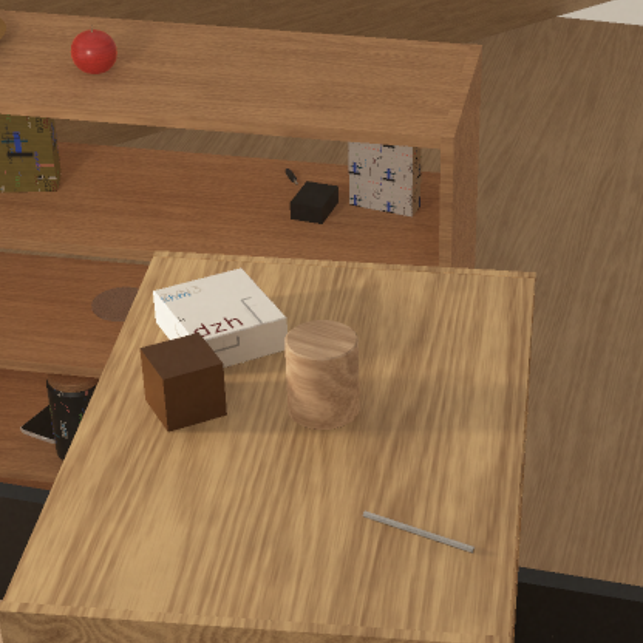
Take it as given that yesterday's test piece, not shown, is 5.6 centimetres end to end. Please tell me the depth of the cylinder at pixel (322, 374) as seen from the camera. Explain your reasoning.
True span ≈ 7.1 cm
Opposite edges: (320, 320), (323, 428)
Apparent span = √((323 - 320)² + (428 - 320)²) = 108 px
Focal length ≈ 1670 px
Depth = focal length × true span / apparent span = 1670 × 7.1 / 108 = 109.8 cm
